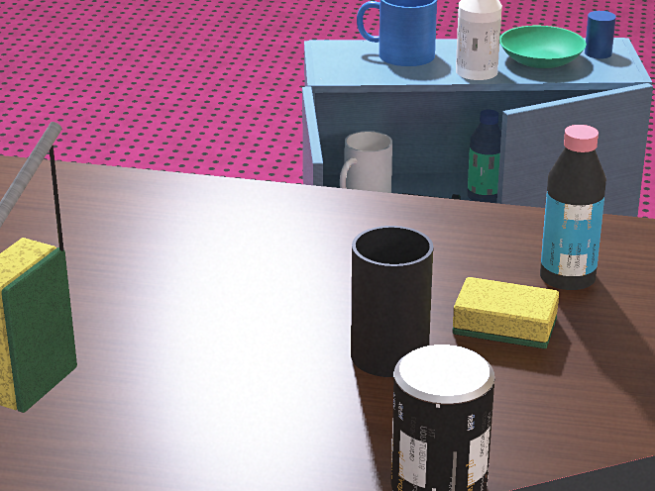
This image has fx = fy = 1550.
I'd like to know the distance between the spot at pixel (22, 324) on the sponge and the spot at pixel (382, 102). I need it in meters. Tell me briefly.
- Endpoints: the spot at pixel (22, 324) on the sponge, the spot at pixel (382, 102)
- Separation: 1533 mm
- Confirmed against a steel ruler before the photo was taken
1.533 metres, as you mentioned.
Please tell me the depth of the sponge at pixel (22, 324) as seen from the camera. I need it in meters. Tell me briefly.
1.081 metres from the camera.
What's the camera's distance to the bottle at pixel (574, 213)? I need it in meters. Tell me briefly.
That's 1.403 metres.
